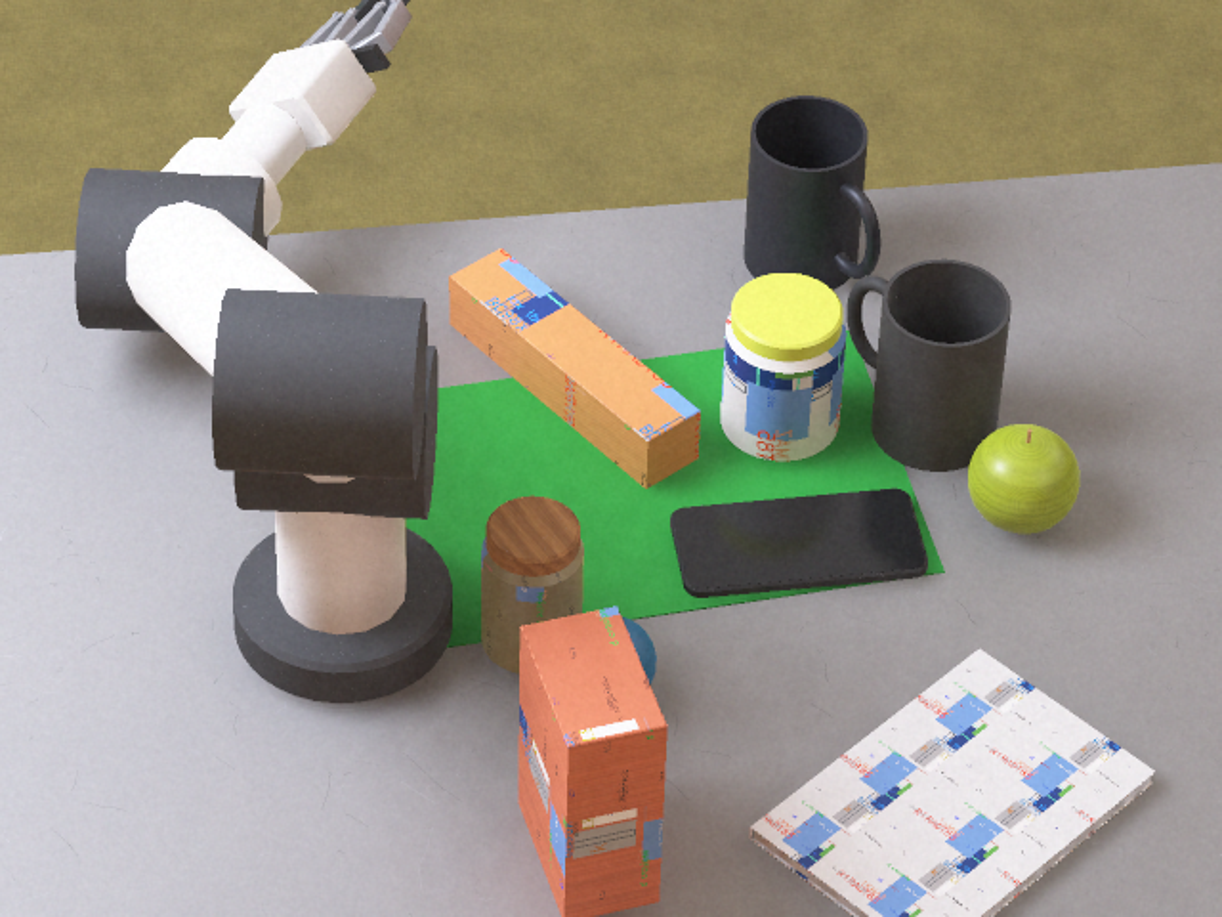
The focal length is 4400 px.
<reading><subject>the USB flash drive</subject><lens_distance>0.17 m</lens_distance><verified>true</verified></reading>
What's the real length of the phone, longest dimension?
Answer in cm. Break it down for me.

Depth ≈ 277.6 cm
Opposite edges: (677, 554), (918, 532)
Size in the image = √((918 − 677)² + (554 − 532)²) = 242 px
Physical size = depth × size in the image / focal length = 277.6 × 242 / 4400 = 15.3 cm
